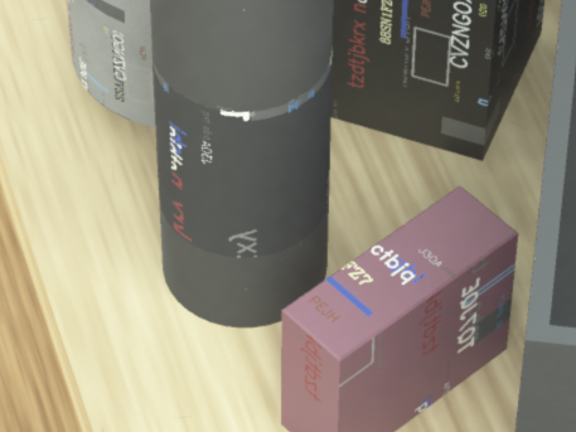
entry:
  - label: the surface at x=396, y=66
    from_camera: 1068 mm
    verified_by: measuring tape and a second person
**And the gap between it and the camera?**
I'll go with the given 1068 mm.

